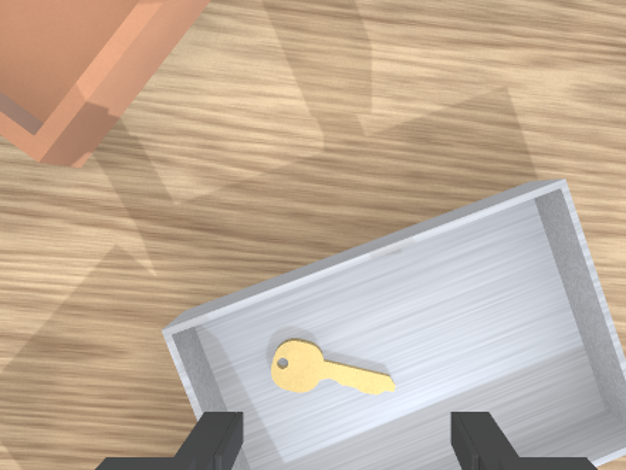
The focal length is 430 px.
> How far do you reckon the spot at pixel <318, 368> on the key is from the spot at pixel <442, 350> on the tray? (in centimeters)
4.6 centimeters
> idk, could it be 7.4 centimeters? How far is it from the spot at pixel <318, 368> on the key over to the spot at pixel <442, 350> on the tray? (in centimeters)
4.6 centimeters
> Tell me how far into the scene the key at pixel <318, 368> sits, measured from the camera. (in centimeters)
15.8 centimeters
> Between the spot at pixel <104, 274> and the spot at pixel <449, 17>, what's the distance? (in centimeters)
15.7 centimeters
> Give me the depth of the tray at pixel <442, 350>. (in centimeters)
16.1 centimeters
